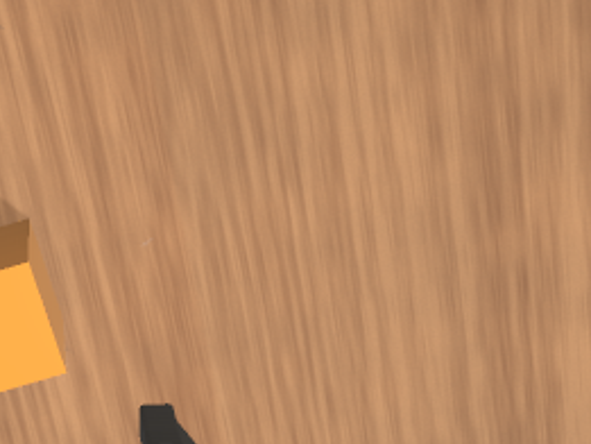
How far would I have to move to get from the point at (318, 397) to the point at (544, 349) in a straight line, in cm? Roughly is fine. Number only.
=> 8
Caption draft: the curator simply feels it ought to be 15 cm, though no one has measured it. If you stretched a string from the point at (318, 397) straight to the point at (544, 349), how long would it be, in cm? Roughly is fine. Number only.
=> 8
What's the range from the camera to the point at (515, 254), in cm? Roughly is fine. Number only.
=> 32
